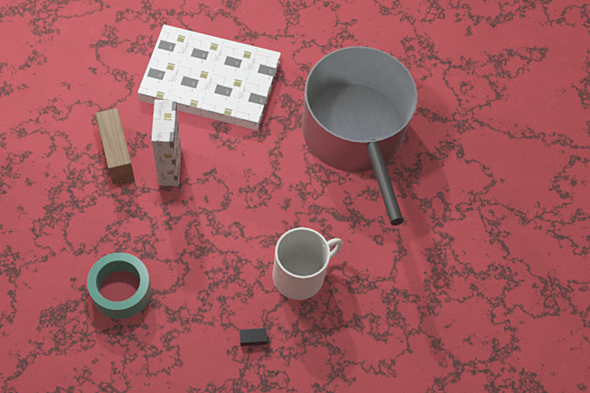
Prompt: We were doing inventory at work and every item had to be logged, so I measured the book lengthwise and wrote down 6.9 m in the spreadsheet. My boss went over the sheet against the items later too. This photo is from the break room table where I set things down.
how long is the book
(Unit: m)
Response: That 6.9 m doesn't fit this picture. I'd estimate 0.24 m.

